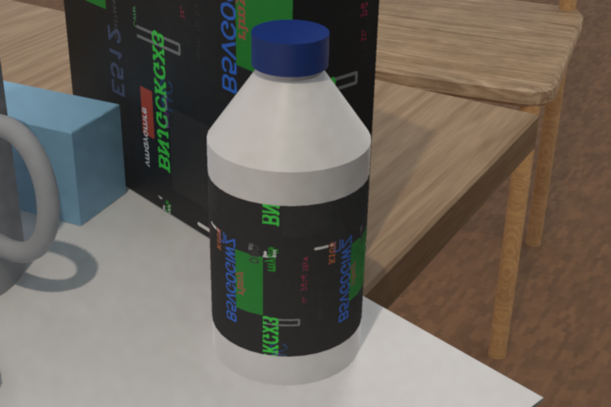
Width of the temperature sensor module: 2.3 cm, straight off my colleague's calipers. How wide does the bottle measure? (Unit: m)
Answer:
0.064
